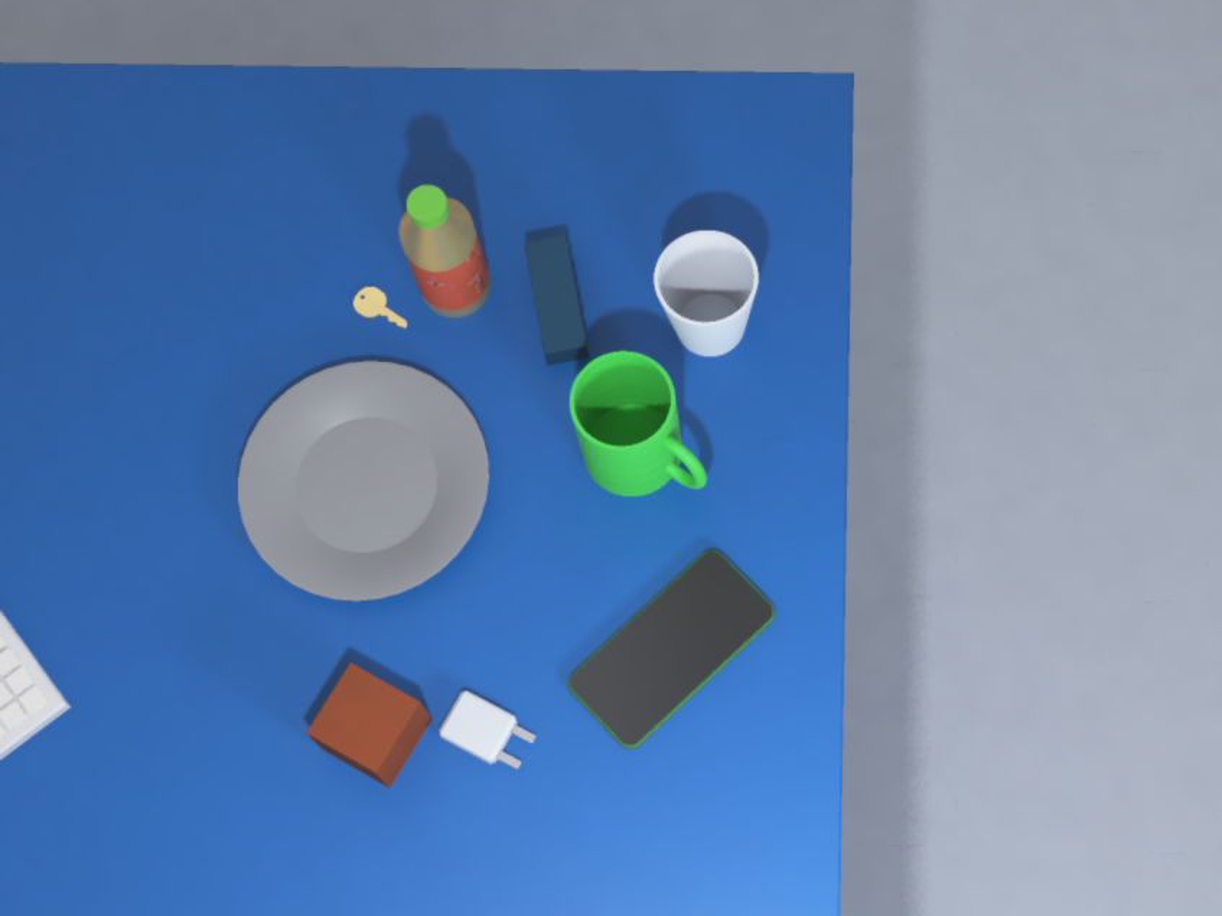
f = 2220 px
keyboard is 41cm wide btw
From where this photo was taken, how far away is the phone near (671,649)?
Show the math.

Actual size: about 7.5 cm
Opposite edges: (638, 613), (705, 685)
Size in the image = sqrt((705 - 638)^2 + (685 - 613)^2) = 98 px
Depth = focal length * actual size / size in the image = 2220 * 7.5 / 98 = 169.9 cm
